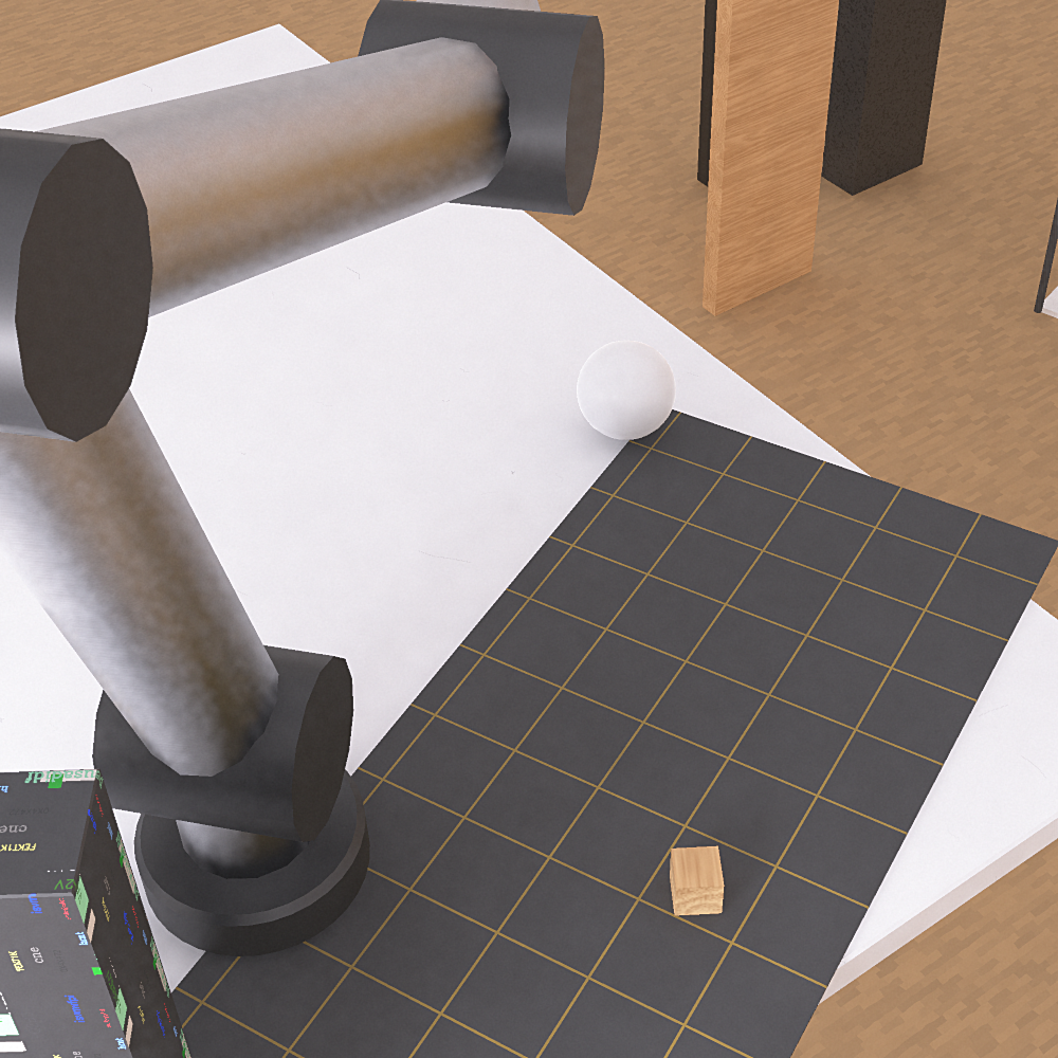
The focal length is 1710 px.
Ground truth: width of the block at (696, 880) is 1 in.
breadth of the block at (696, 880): 1 in
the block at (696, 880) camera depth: 33 in
